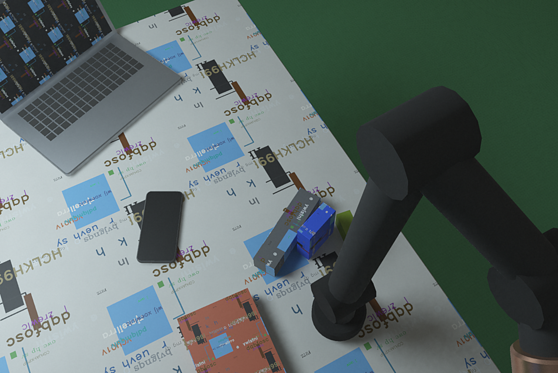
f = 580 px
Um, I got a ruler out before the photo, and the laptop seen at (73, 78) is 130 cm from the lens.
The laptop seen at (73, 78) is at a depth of 130 cm.
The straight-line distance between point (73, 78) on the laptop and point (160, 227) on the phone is 44 cm.
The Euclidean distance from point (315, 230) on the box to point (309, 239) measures 2 cm.
